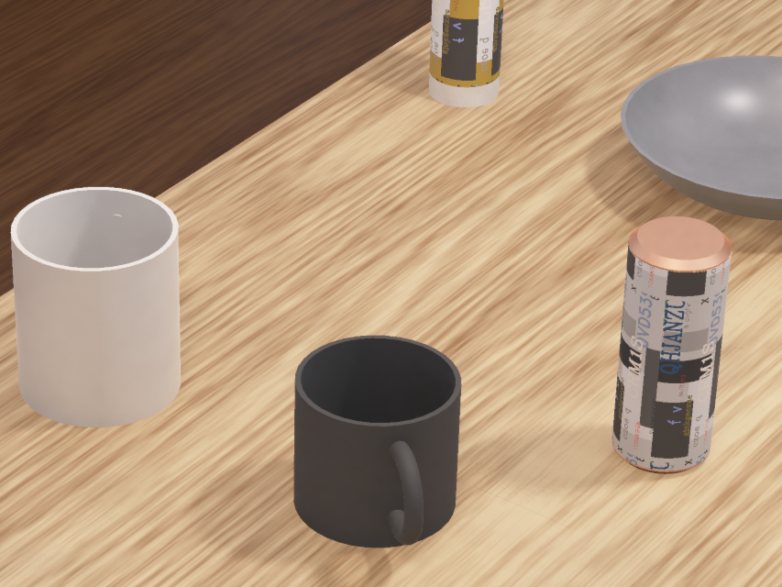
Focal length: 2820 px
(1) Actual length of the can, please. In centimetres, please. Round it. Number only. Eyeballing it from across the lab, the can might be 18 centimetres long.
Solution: 14
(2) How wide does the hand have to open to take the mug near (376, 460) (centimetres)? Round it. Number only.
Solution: 8
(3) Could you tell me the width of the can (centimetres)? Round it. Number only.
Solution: 5
